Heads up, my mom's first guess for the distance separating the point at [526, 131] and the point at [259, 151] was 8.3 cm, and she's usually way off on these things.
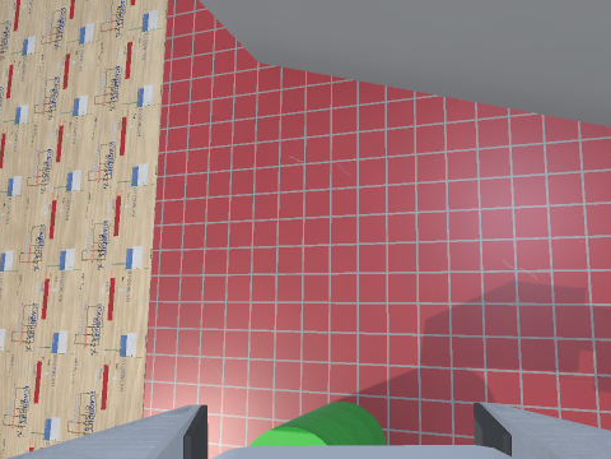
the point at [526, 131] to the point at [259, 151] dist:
11.5 cm.
